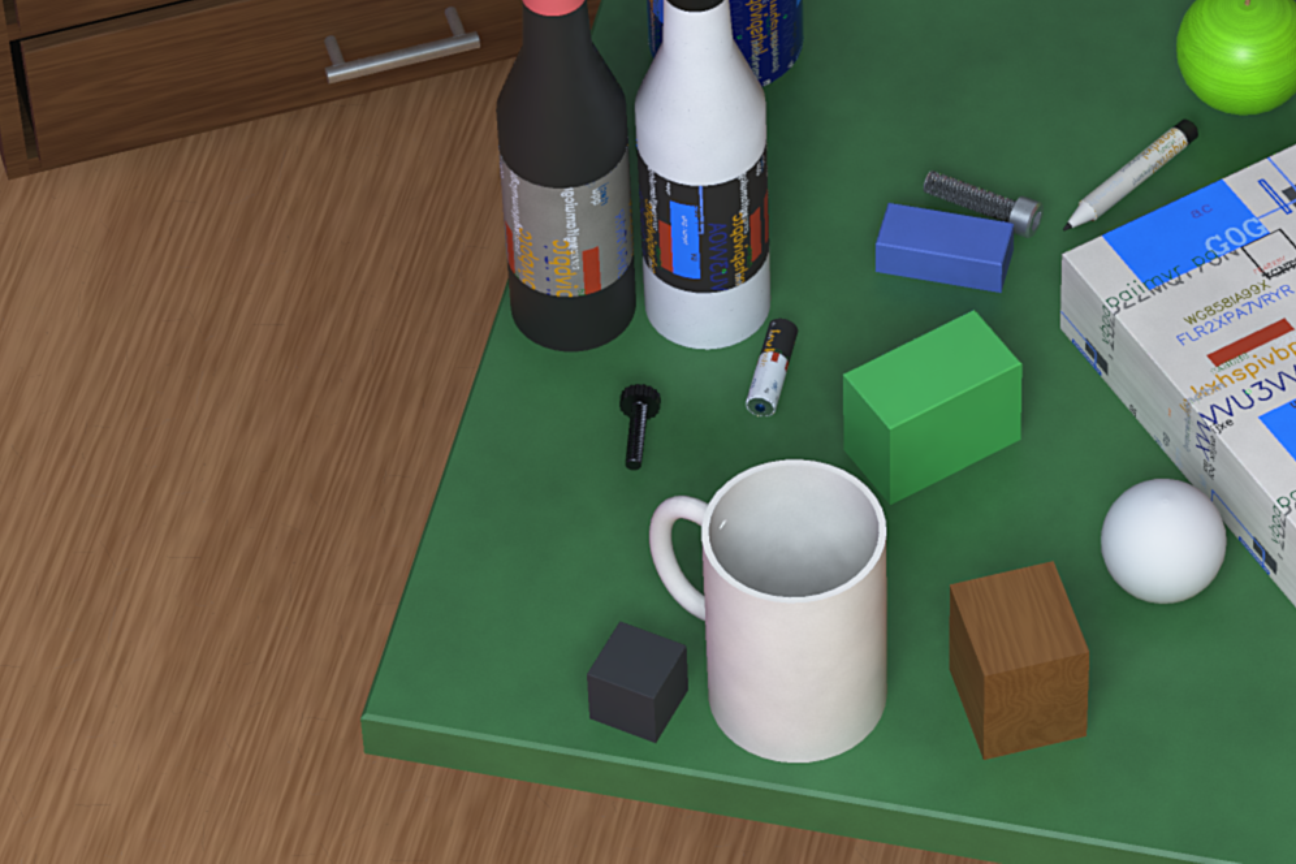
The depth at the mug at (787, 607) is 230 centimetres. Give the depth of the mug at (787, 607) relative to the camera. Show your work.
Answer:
Depth ≈ 230.0 cm (given)
So the depth is 230.0 cm.
